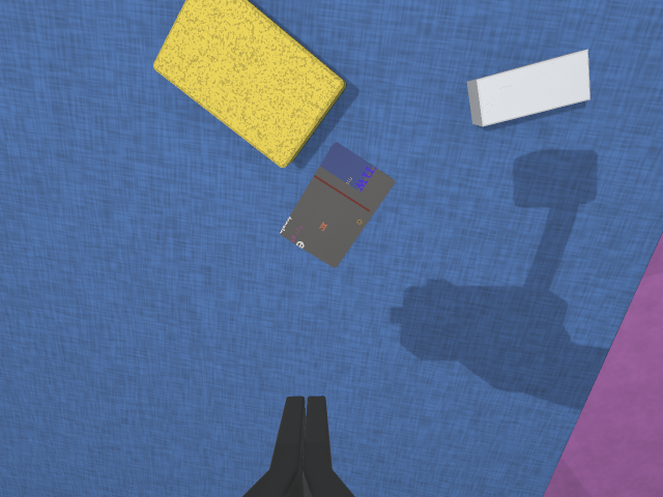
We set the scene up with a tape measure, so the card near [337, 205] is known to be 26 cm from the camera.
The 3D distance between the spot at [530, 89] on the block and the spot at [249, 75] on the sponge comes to 14.7 cm.
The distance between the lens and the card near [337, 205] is 26 cm.
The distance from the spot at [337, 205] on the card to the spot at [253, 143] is 6.7 cm.
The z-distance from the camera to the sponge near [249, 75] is 21.4 cm.
